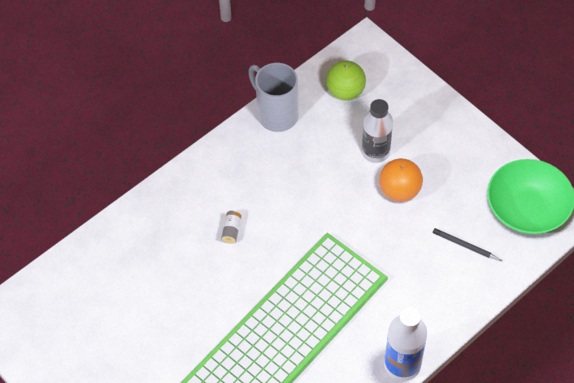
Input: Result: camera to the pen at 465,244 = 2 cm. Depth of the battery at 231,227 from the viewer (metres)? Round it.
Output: roughly 2 m
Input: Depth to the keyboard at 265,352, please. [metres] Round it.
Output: roughly 1.9 m
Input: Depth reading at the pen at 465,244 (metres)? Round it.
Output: That 2 cm doesn't fit this picture. I'd estimate 2 m.
